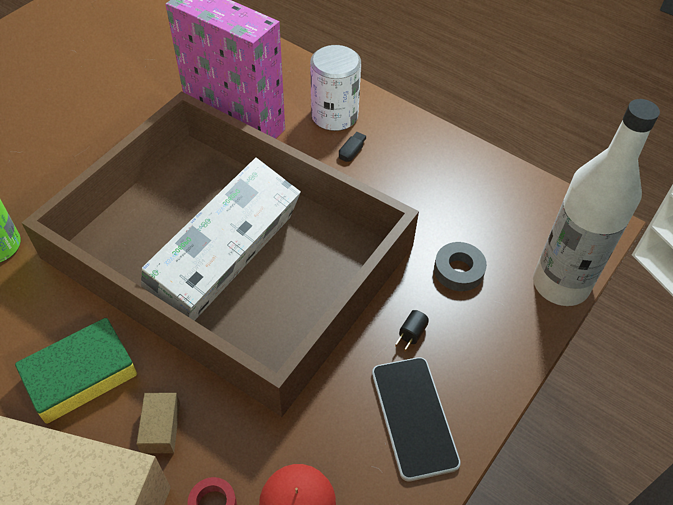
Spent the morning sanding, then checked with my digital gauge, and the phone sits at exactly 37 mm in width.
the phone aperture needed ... 37 mm
